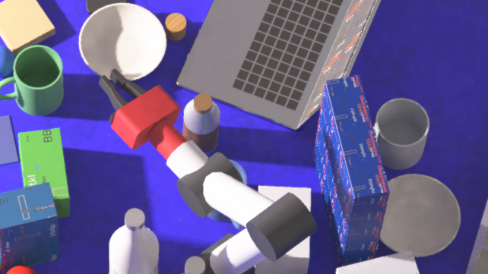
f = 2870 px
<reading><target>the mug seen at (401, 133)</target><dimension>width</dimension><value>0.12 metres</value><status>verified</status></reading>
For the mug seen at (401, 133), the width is 0.12 metres.
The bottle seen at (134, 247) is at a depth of 6.05 metres.
